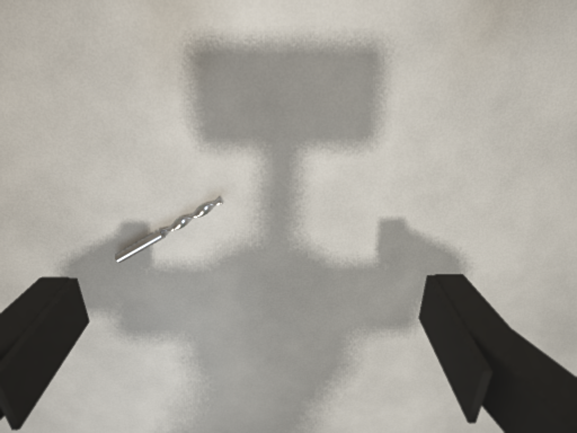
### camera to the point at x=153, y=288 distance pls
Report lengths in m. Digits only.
0.178

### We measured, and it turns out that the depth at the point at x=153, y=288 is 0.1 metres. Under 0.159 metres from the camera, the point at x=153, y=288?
yes

